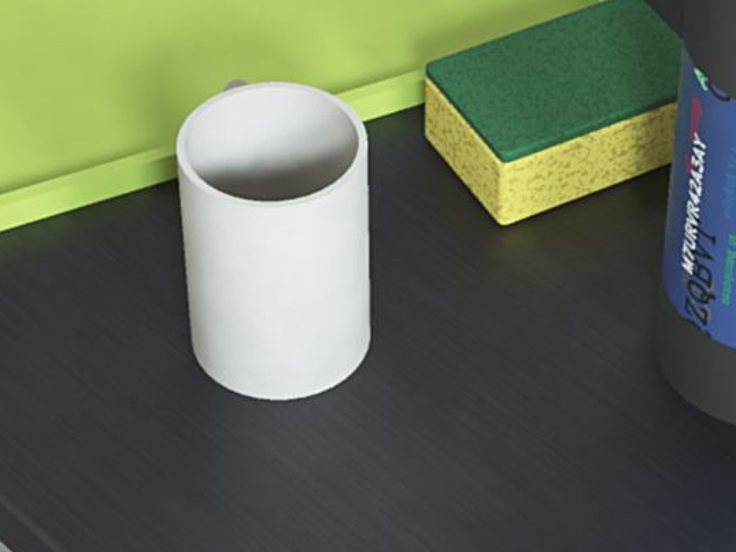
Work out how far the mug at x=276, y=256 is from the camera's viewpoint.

It's about 989 mm away.

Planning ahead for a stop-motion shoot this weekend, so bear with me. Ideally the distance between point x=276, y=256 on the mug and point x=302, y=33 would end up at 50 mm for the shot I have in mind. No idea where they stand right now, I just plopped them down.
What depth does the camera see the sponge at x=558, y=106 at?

Looks like 1103 mm.

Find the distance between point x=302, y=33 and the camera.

Its depth is about 1198 mm.

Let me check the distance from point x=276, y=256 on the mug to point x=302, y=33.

The distance is about 232 mm.

